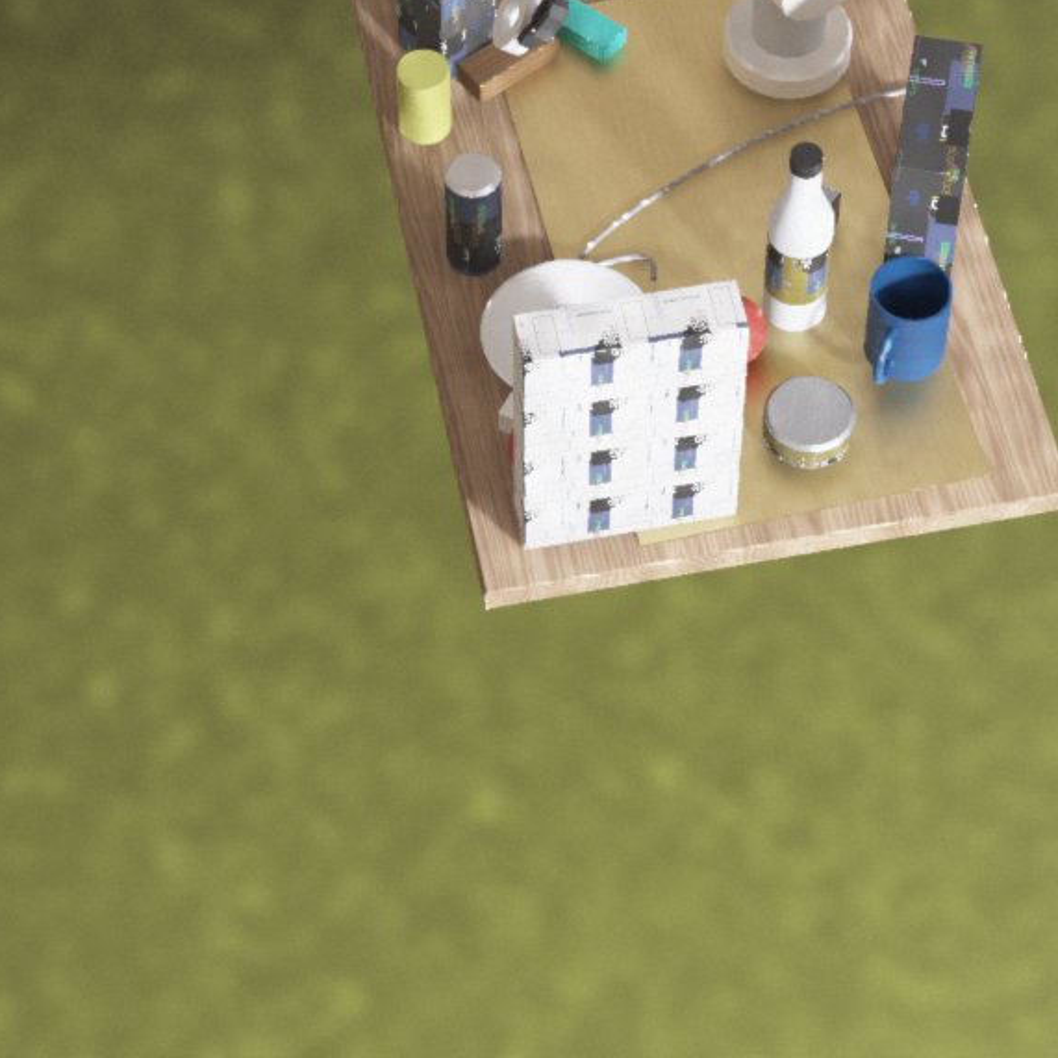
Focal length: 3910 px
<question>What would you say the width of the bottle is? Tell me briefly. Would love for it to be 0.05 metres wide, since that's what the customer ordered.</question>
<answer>The bottle measures 0.06 metres across.</answer>
